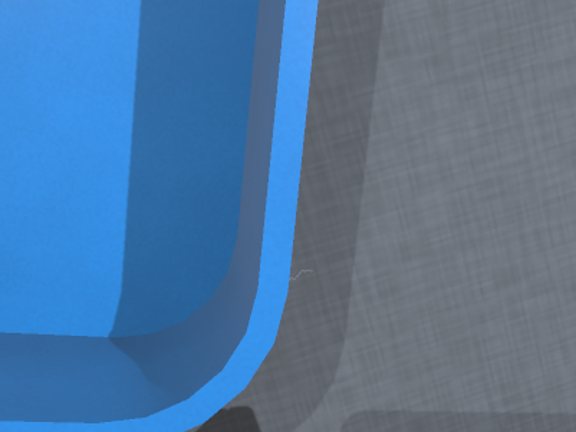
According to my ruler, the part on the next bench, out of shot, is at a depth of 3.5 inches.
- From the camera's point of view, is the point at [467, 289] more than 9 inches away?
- no
